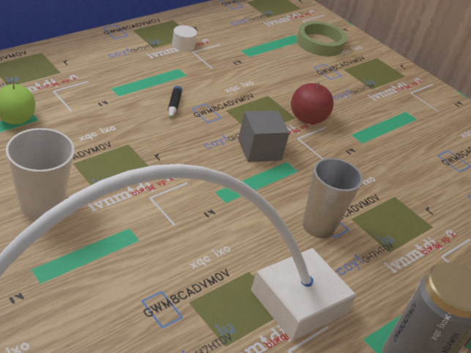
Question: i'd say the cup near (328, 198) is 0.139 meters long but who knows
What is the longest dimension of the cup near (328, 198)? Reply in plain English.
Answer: Somewhere around 0.112 meters.

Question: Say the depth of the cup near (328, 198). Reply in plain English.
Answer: 0.854 meters.

